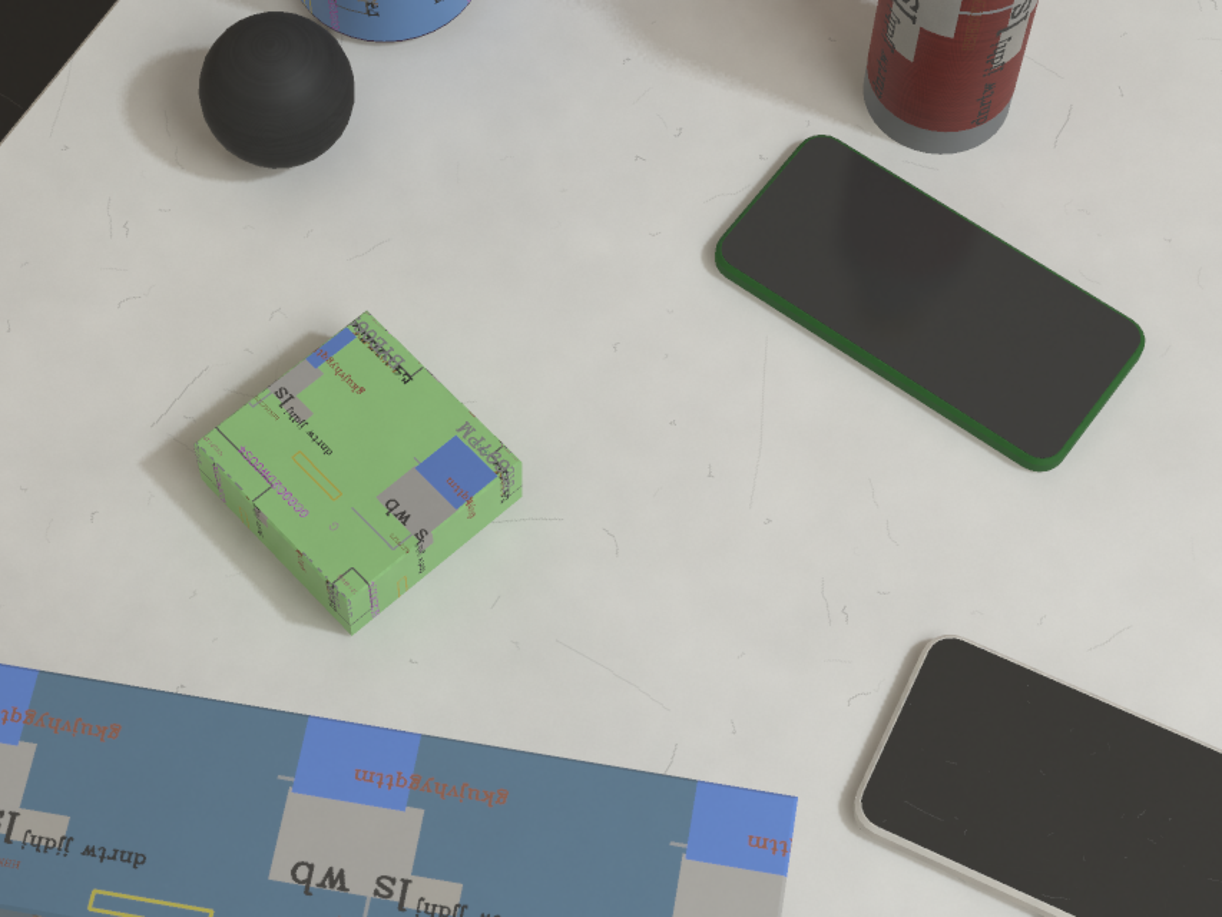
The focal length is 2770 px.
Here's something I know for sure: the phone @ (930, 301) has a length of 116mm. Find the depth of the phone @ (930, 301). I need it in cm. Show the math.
Real span ≈ 11.6 cm (your figure)
Edge pixels: (760, 191), (1101, 408)
Span in the image = √((1101 − 760)² + (408 − 191)²) = 404 px
Depth = focal length × real span / span in the image = 2770 × 11.6 / 404 = 79.5 cm
